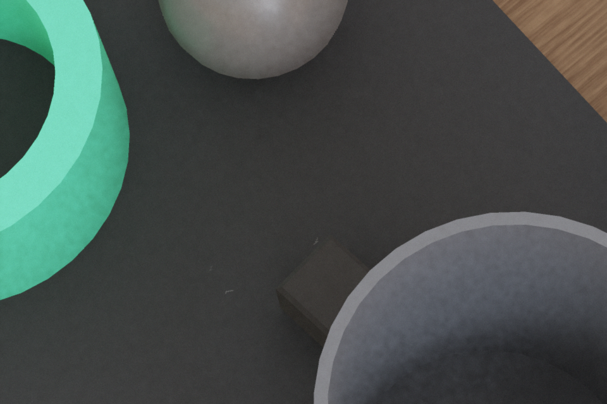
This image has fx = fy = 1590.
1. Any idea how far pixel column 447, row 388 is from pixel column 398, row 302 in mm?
80mm.
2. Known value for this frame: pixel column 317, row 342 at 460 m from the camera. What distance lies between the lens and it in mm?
It looks closer to 460mm, so I'd double-check that 460 m.
